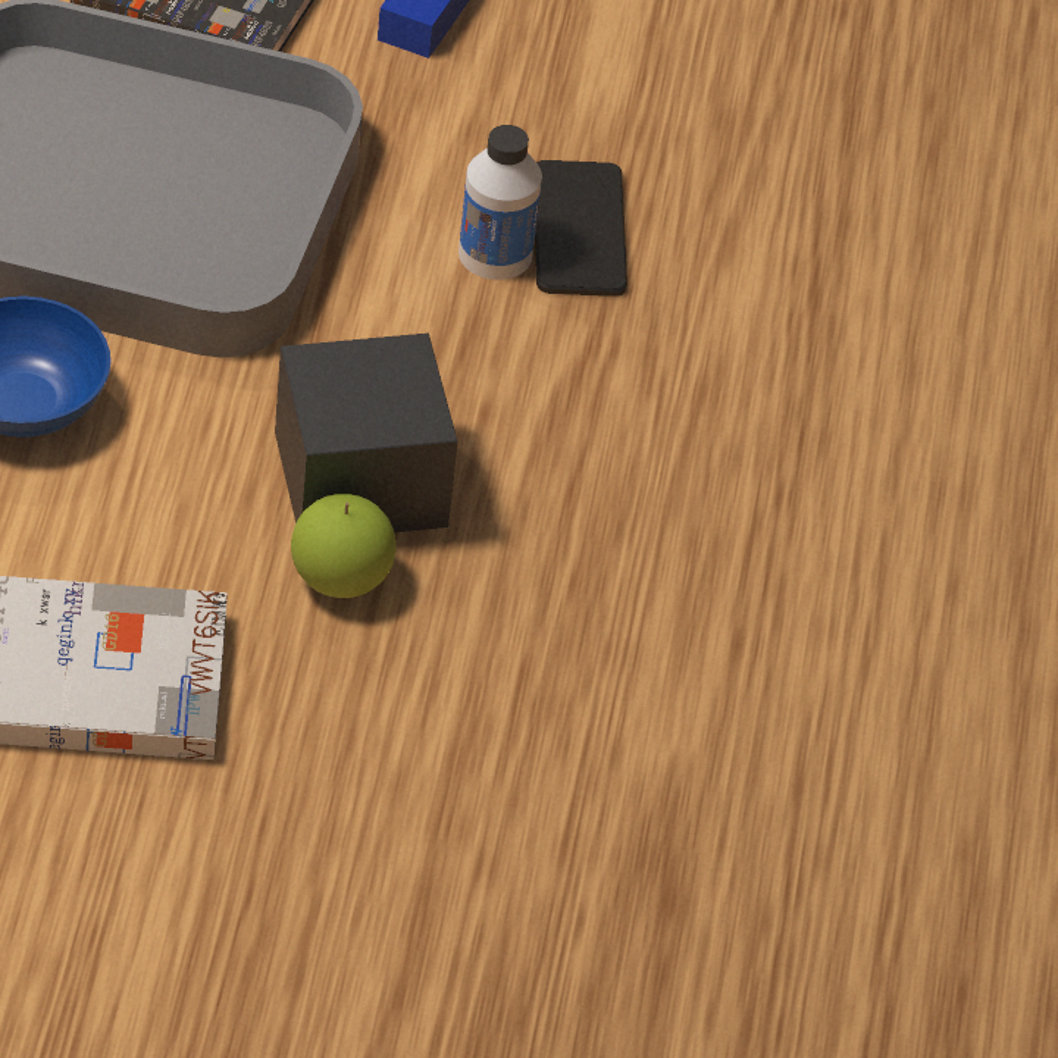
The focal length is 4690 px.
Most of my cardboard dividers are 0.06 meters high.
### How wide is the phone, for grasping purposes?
roughly 0.07 meters

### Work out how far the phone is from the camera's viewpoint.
Maybe 3.58 meters.

